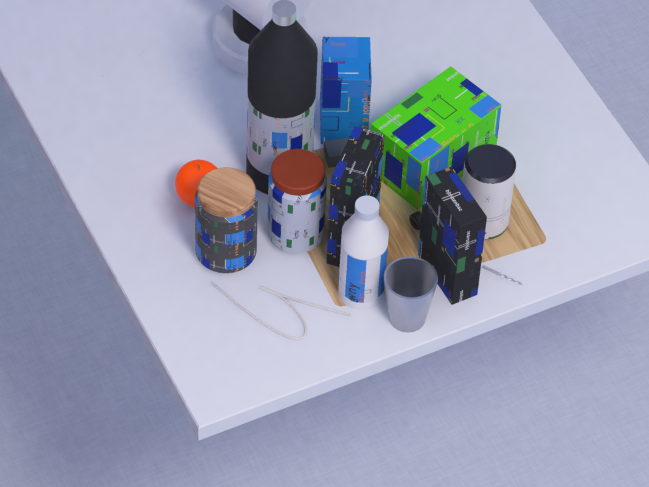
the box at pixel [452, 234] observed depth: 3.46 m
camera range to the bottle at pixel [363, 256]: 3.45 m
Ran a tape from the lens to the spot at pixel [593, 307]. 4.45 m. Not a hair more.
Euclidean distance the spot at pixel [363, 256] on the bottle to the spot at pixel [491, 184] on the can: 0.2 m
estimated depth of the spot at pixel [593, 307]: 4.45 m
